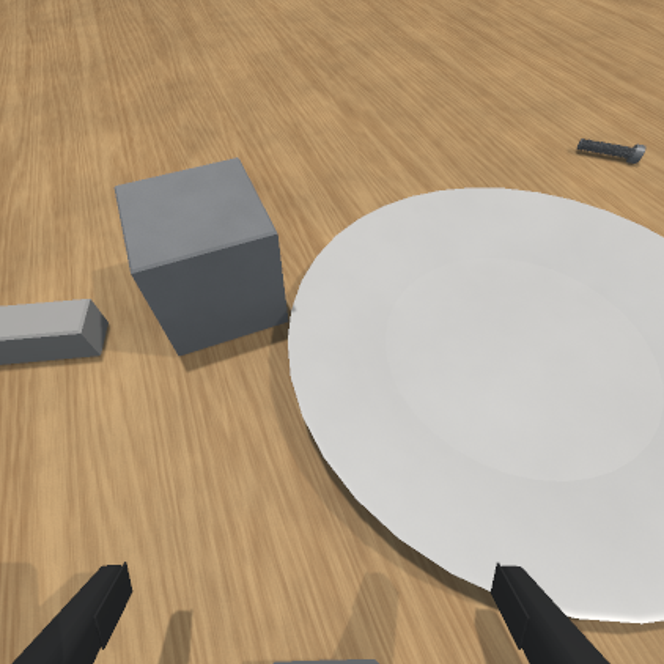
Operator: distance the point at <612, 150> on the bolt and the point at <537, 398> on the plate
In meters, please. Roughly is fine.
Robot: 0.24 m
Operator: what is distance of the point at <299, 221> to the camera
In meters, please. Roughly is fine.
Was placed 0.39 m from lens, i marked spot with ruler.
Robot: 0.39 m
